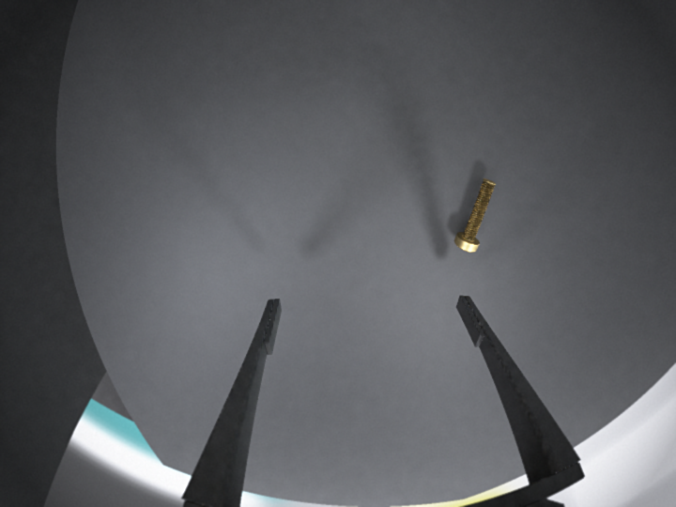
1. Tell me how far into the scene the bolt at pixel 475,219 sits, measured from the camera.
10.9 centimeters
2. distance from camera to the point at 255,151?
10.5 centimeters
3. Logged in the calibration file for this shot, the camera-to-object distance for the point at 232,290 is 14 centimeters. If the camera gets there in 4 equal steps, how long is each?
3.5 centimeters
